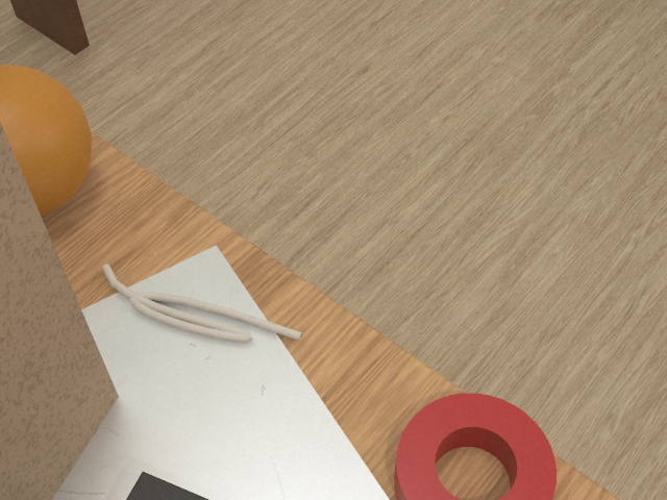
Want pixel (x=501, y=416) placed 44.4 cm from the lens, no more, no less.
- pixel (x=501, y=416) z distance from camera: 36.7 cm
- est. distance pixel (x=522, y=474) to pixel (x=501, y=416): 2.5 cm
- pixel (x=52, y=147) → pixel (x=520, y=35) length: 156.6 cm
